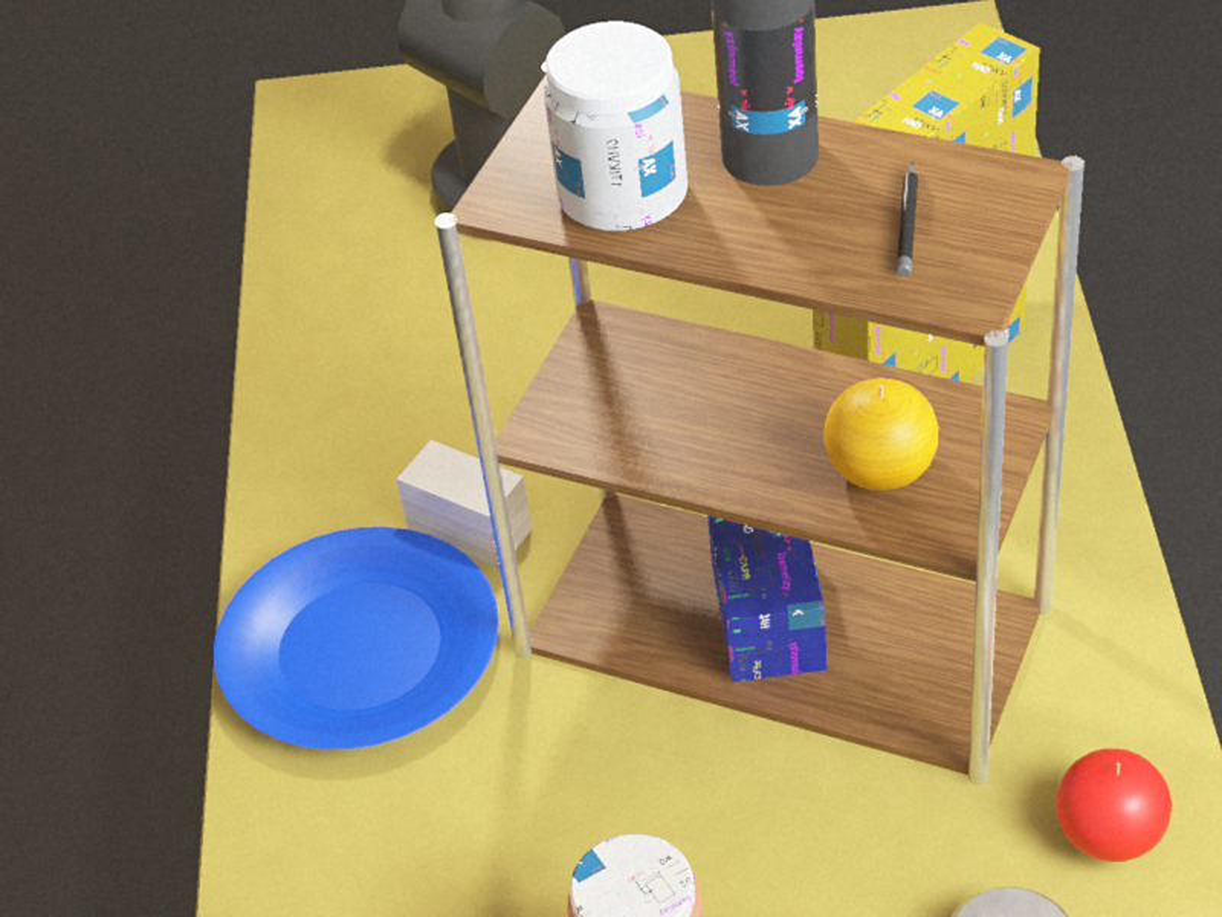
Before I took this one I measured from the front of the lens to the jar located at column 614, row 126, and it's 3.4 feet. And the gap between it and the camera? 3.4 feet.
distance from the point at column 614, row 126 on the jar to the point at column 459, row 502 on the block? About 1.2 feet.
